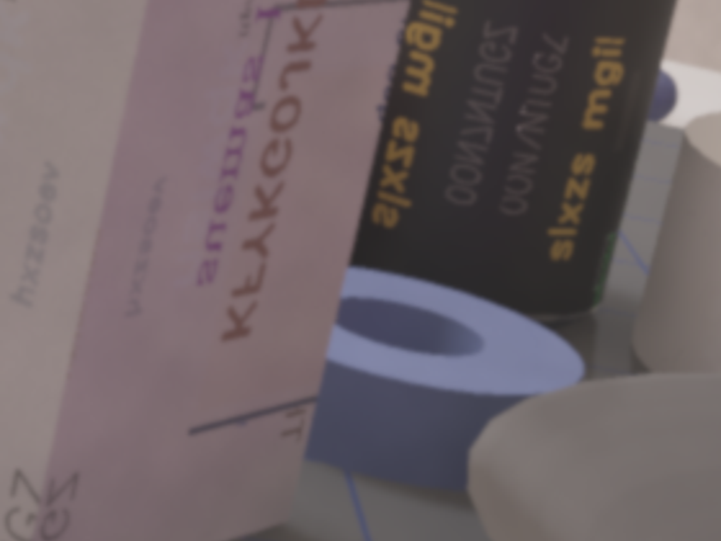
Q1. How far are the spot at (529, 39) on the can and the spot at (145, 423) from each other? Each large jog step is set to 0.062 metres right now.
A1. about 0.201 metres

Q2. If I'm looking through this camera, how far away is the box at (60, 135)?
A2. about 0.496 metres

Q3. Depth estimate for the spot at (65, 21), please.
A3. about 0.493 metres

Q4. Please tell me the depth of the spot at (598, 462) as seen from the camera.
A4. about 0.587 metres

